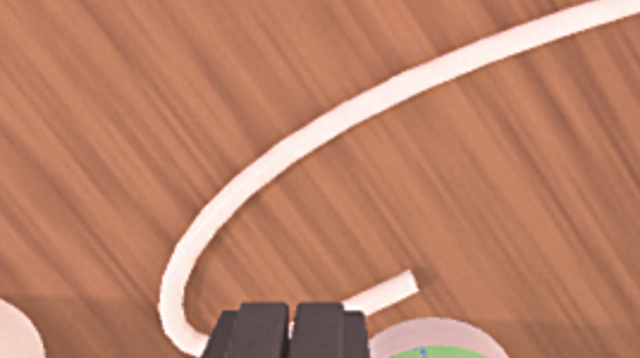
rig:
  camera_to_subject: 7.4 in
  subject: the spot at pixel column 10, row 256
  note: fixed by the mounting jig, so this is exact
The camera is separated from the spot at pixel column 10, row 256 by 7.4 in.
